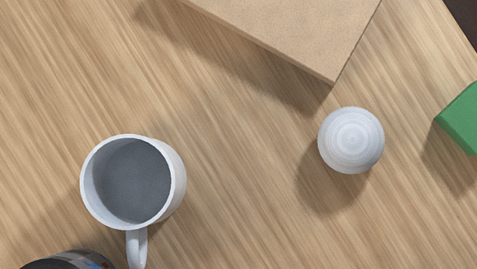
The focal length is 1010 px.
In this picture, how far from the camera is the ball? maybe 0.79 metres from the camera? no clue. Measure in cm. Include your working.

Physical span ~ 5.5 cm
Edge pixels: (327, 116), (374, 163)
Span in the image = sqrt((374 - 327)**2 + (163 - 116)**2) = 66 px
Depth = focal length * physical span / span in the image = 1010 * 5.5 / 66 = 84.2 cm
